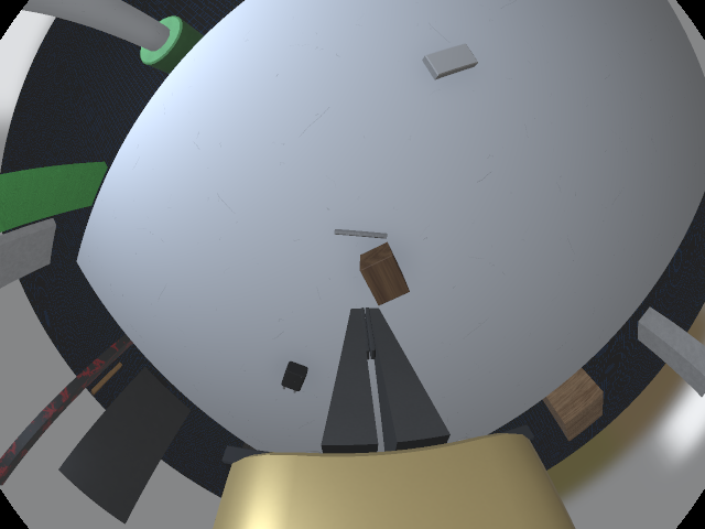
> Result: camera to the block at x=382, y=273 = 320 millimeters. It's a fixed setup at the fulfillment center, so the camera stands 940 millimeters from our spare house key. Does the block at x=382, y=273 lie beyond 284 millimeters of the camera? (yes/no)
Yes
